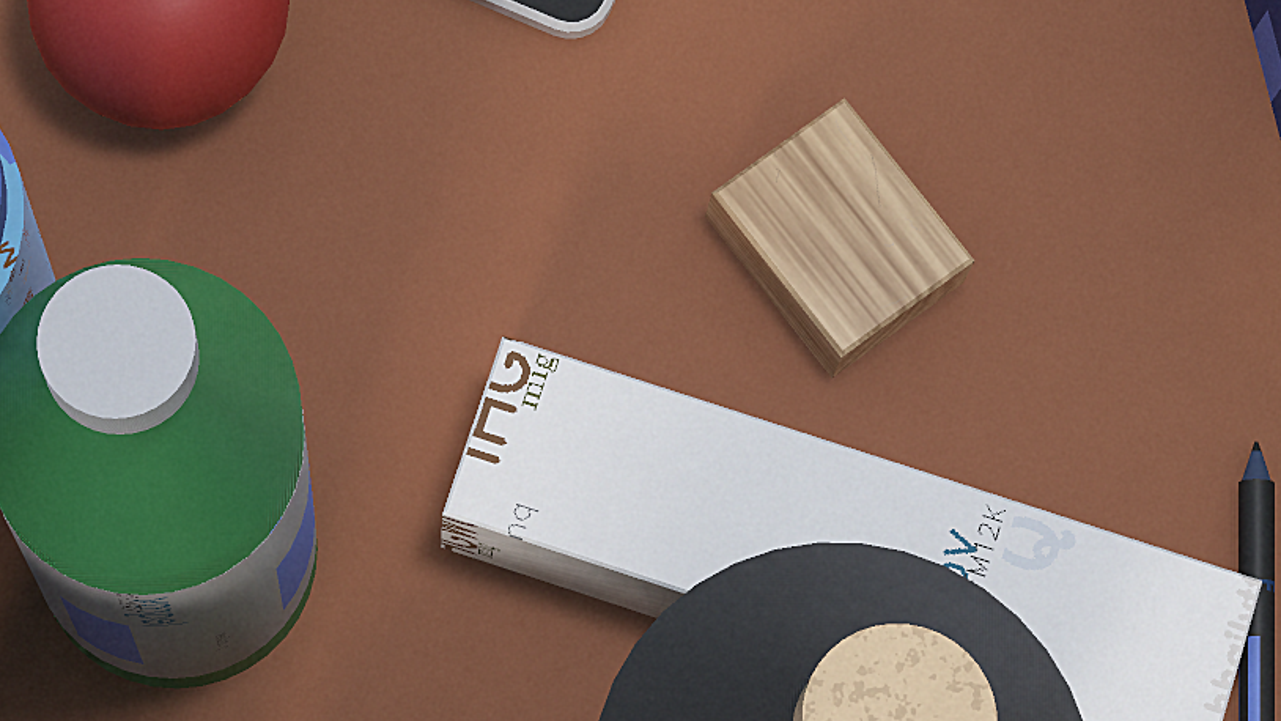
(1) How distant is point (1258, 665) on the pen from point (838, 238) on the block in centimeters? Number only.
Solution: 14
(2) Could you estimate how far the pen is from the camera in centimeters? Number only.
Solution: 89.1
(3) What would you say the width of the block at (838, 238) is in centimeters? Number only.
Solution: 4.4
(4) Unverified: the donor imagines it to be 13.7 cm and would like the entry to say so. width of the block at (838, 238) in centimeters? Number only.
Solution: 4.4
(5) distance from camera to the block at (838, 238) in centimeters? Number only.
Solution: 90.2
